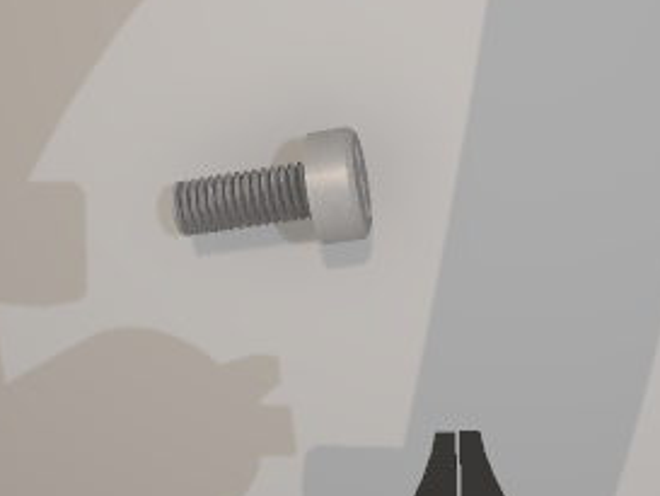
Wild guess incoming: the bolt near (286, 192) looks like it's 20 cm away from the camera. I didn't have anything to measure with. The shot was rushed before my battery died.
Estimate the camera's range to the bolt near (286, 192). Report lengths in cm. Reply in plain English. The bolt near (286, 192) has a depth from the camera of 25.4 cm.
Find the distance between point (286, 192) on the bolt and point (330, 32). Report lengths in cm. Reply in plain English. The direct distance between point (286, 192) on the bolt and point (330, 32) works out to 5.9 cm.
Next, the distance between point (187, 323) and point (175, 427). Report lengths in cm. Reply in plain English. In the real scene, point (187, 323) and point (175, 427) are separated by 4.9 cm, point to point.
